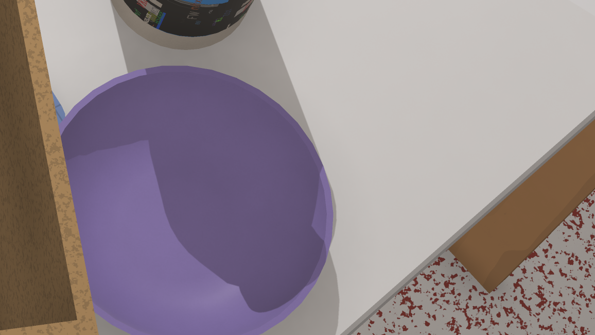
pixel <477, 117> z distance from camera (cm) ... 117.1
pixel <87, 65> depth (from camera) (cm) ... 113.2
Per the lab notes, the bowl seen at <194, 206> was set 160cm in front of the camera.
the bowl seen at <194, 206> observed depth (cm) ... 160
